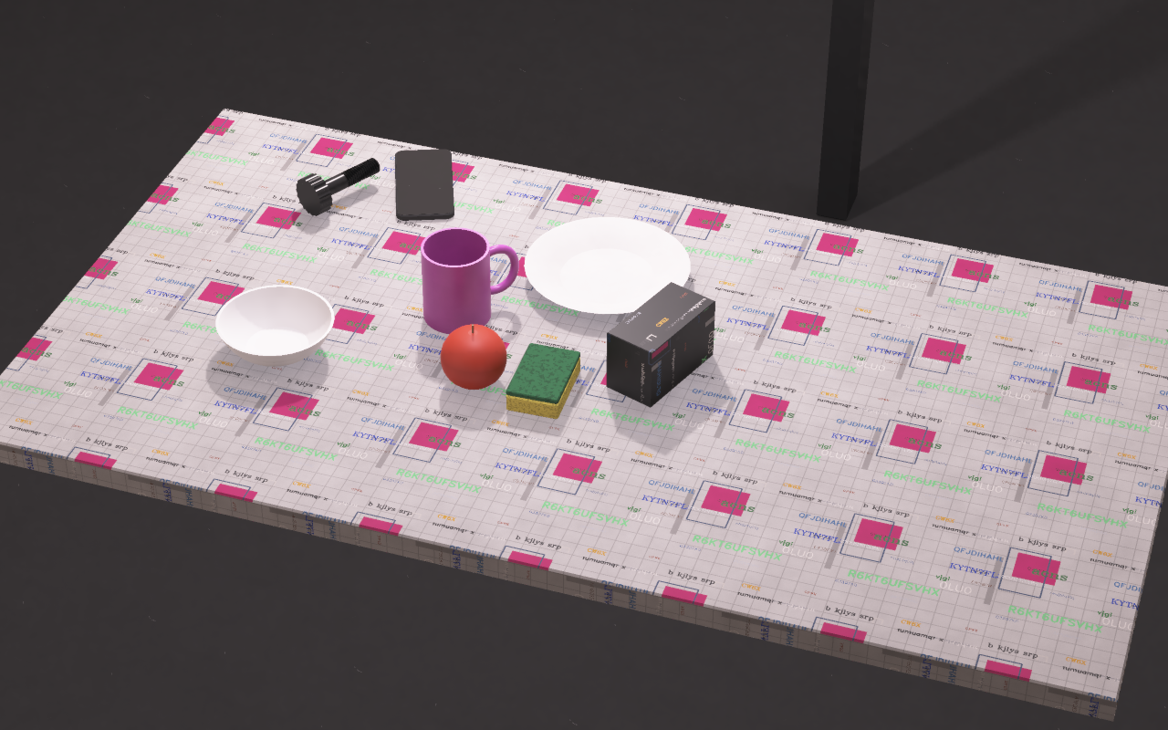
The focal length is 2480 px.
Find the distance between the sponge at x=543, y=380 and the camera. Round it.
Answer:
~266 centimetres
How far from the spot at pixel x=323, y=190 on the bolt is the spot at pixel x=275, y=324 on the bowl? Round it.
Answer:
~22 centimetres
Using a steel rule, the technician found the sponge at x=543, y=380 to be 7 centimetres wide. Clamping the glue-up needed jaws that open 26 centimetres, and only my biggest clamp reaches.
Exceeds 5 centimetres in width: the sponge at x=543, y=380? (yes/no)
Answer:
yes
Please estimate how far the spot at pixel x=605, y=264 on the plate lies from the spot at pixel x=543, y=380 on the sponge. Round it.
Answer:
~28 centimetres
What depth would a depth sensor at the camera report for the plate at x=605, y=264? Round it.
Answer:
~311 centimetres
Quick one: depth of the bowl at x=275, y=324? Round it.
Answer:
~301 centimetres
